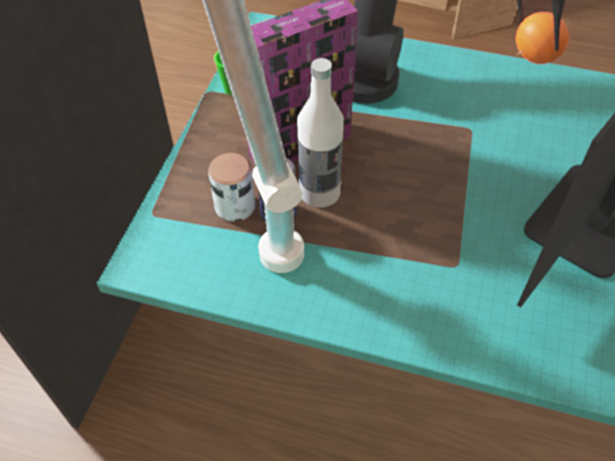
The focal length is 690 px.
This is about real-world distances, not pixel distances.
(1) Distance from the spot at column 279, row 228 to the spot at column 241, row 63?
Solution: 0.348 m
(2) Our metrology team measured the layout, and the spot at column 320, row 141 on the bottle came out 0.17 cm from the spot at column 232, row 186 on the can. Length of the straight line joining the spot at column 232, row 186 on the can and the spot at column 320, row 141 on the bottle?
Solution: About 0.171 m, going by the photo. Is 0.17 cm a typo?
